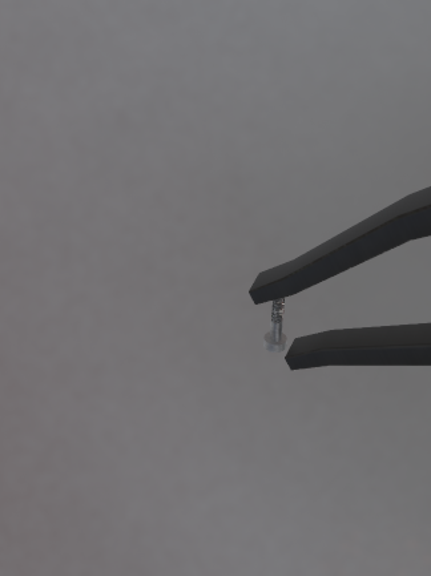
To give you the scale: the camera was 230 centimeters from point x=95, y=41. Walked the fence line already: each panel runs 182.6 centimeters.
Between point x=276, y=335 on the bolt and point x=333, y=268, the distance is 5.9 centimeters.
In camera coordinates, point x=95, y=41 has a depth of 230 centimeters.
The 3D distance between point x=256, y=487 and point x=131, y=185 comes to 31.6 centimeters.
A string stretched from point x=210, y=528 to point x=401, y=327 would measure 102 centimeters.
